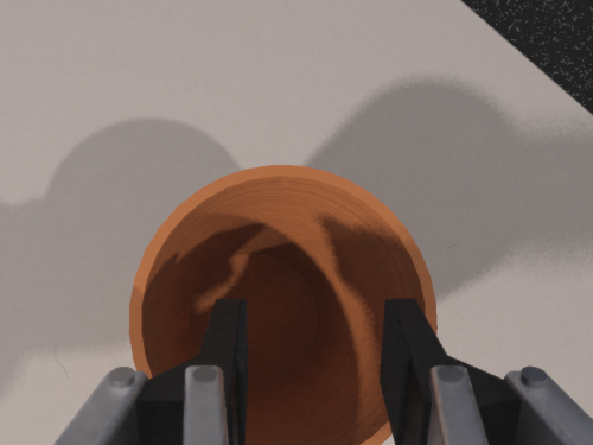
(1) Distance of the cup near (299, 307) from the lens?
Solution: ~251 millimetres
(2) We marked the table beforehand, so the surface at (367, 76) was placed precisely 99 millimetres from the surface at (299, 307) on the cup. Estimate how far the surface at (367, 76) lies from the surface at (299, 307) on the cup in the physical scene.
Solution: 99 millimetres
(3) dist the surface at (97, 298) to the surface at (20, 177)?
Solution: ~54 millimetres
